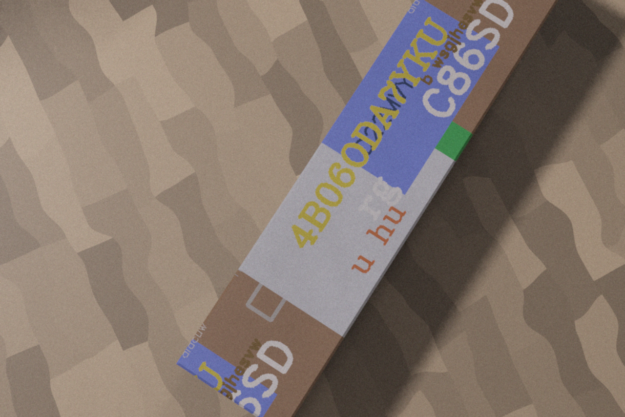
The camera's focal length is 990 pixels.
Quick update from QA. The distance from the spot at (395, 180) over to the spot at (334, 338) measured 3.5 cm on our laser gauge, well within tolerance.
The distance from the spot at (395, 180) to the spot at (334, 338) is 3.5 cm.
